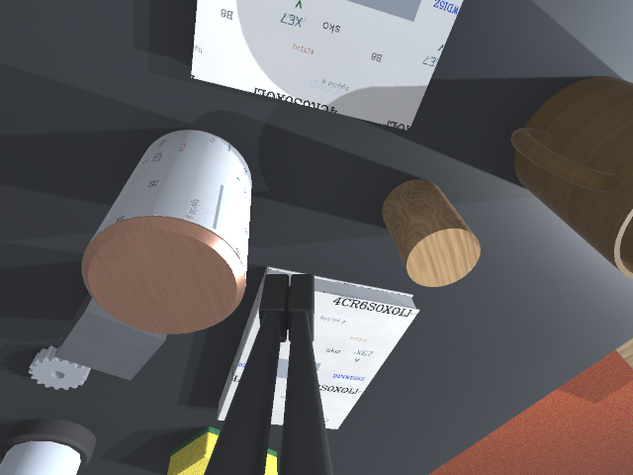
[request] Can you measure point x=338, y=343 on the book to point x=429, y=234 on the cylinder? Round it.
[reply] I get 17 centimeters.
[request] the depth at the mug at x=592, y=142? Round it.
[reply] 22 centimeters from the camera.
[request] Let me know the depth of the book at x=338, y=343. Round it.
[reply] That's 36 centimeters.
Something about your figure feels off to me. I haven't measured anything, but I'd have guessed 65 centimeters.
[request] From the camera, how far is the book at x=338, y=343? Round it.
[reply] Around 36 centimeters.
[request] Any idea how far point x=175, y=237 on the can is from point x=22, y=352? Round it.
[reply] Roughly 30 centimeters in a straight line.
